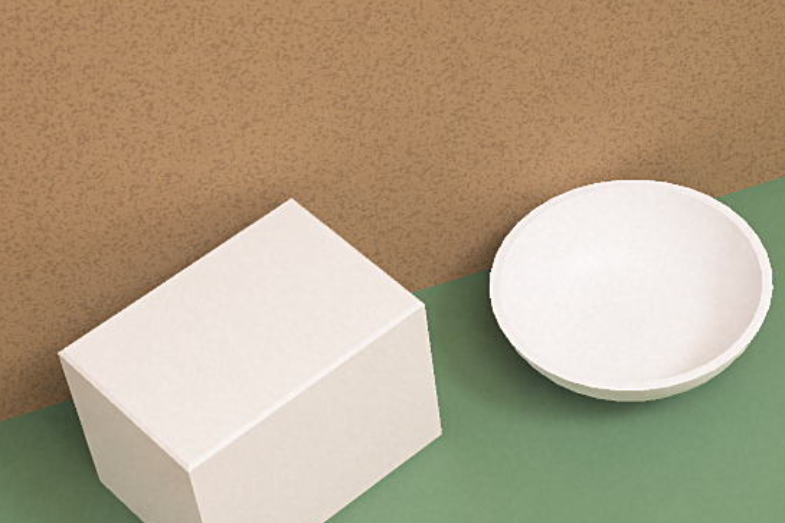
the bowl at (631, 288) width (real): 0.085 metres
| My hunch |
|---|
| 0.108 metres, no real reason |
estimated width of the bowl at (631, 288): 0.085 metres
